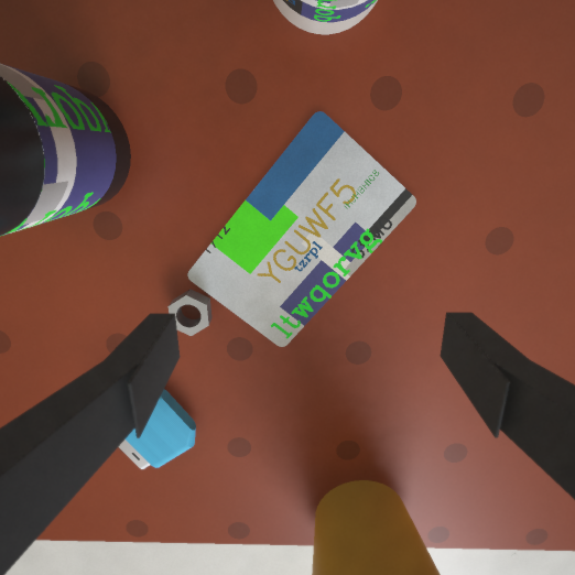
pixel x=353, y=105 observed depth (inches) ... 6
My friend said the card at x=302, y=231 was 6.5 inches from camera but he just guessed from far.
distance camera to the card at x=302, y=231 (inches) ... 6.6
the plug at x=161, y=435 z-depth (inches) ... 7.4
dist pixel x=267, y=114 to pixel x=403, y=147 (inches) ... 2.1
